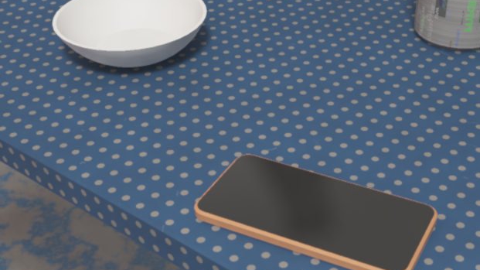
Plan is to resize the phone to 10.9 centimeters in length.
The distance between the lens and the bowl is 68.9 centimeters.
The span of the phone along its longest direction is 15 centimeters.
